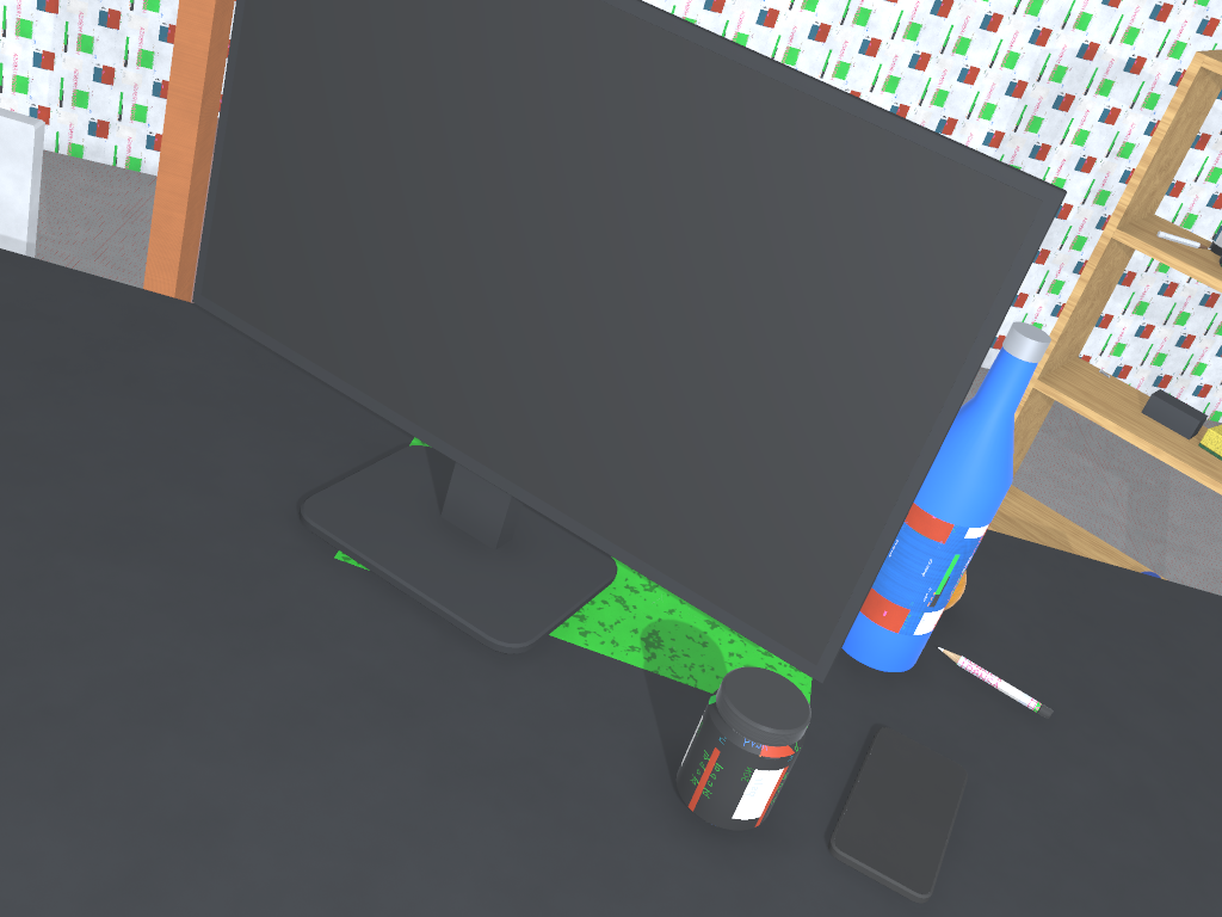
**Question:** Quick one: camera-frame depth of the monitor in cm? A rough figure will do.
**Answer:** ~93 centimetres.

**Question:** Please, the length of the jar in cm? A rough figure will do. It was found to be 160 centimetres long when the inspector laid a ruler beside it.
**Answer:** About 11 centimetres, going by the photo. Is 160 centimetres a typo?

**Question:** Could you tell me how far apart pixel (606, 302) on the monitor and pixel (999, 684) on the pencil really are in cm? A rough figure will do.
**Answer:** ~48 centimetres.

